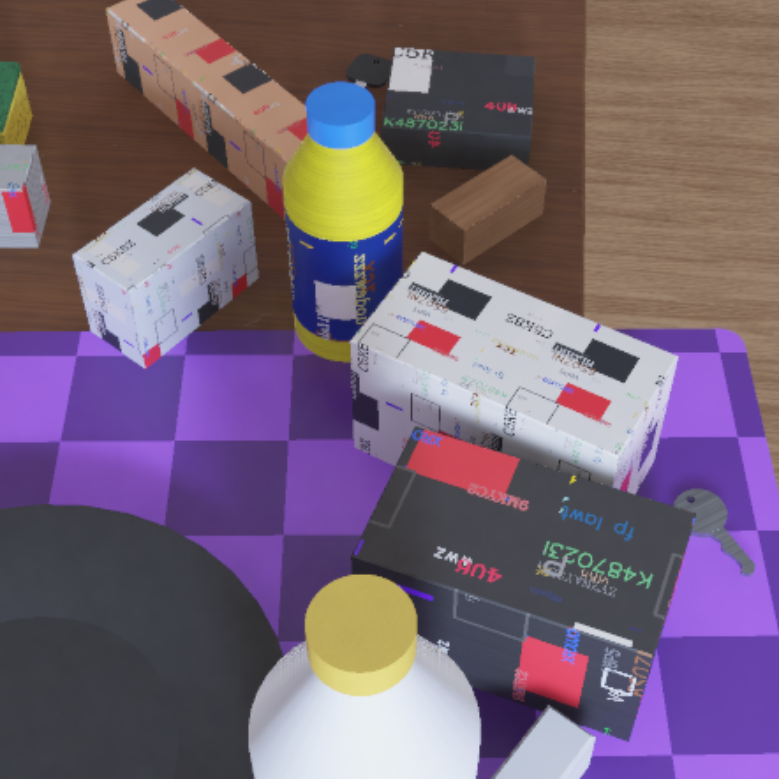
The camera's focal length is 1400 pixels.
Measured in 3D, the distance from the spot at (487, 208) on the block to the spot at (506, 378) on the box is 0.17 meters.
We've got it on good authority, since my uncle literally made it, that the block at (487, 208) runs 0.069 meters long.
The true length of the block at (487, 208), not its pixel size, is 0.069 meters.
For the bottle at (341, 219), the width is 0.054 meters.
